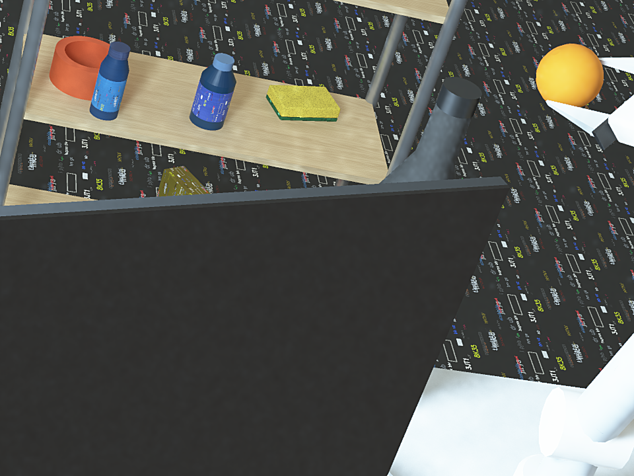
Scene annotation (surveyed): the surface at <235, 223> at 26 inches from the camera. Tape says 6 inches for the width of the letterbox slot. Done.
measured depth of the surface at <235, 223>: 26 inches
